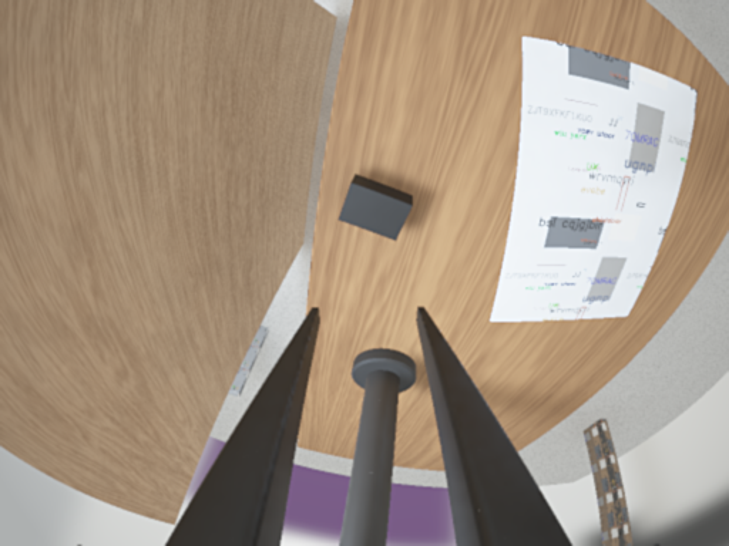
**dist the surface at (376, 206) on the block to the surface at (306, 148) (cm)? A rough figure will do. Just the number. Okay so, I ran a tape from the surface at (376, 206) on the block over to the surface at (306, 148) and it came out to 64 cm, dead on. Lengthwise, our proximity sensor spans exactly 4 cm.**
64

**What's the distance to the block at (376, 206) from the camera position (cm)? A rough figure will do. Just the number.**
18

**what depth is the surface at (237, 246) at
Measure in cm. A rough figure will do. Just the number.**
47

